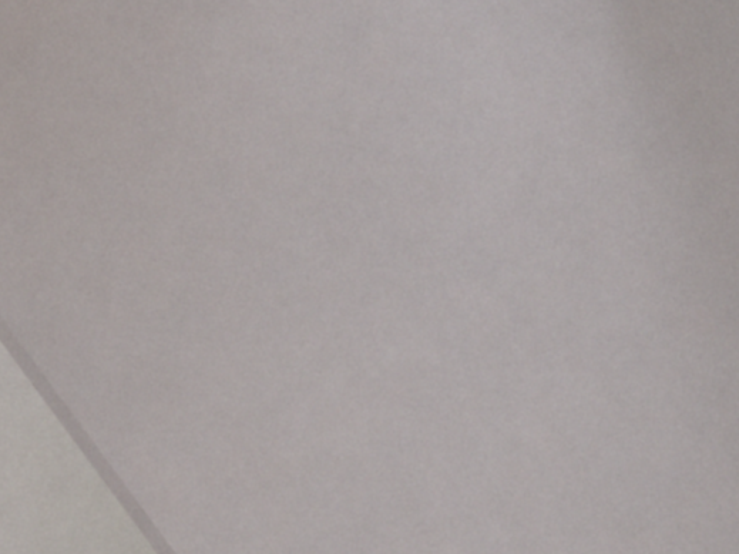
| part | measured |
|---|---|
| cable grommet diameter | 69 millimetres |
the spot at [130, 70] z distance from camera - 524 millimetres
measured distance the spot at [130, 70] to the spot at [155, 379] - 32 millimetres
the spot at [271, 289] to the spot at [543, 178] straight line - 30 millimetres
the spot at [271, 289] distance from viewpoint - 517 millimetres
